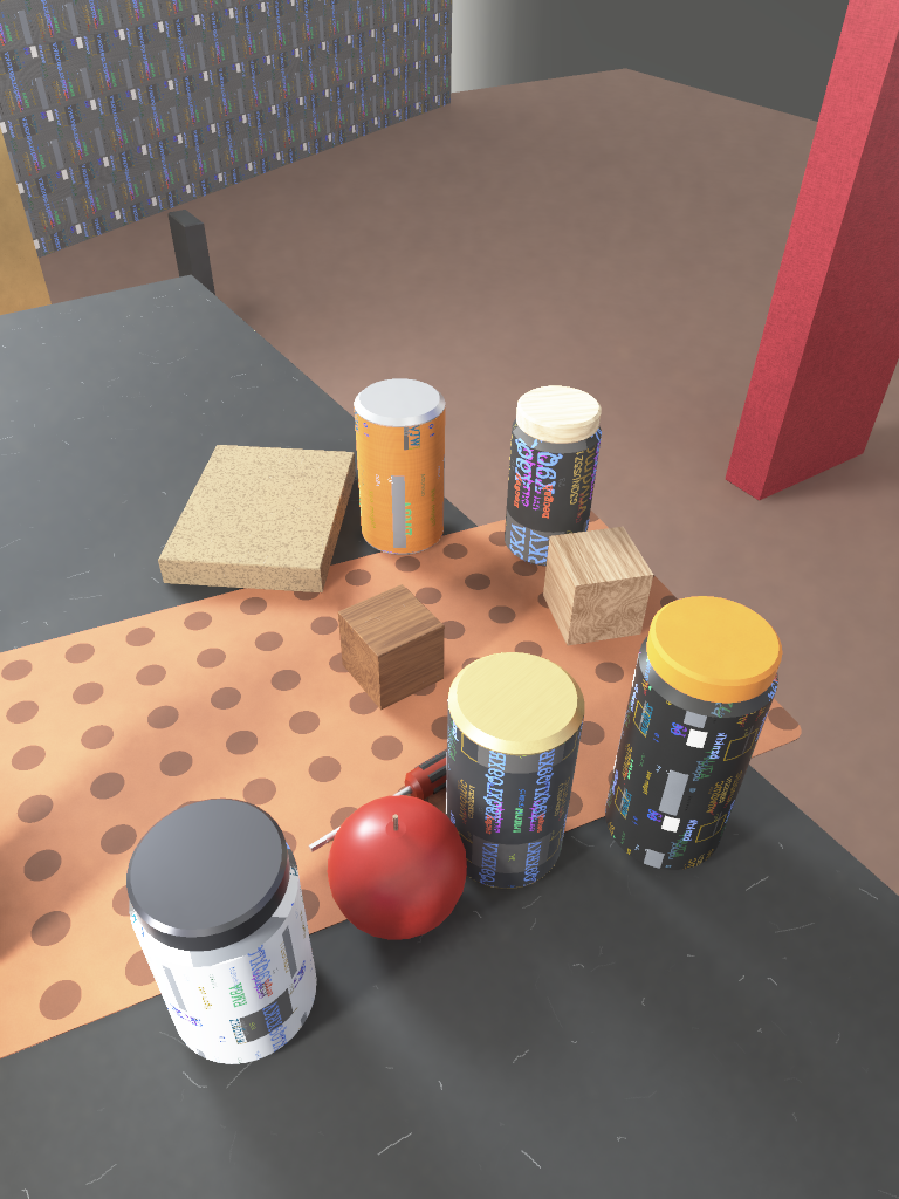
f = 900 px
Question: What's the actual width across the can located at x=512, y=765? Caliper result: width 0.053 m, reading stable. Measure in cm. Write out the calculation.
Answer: Physical span = 5.3 cm (from the question)
No estimate is needed, so the answer is 5.3 cm.
